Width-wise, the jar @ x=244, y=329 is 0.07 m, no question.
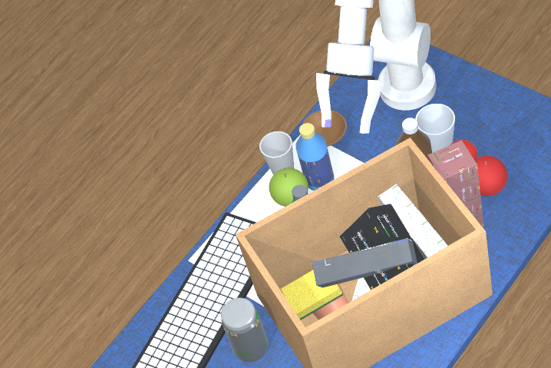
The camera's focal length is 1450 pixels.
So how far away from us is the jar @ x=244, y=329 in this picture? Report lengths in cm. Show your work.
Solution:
Actual span = 7.0 cm (your figure)
Edge pixels: (227, 336), (261, 323)
Span in pixels = sqrt((261 - 227)^2 + (336 - 323)^2) = 36 px
Depth = focal length * actual span / span in pixels = 1450 * 7.0 / 36 = 281.9 cm
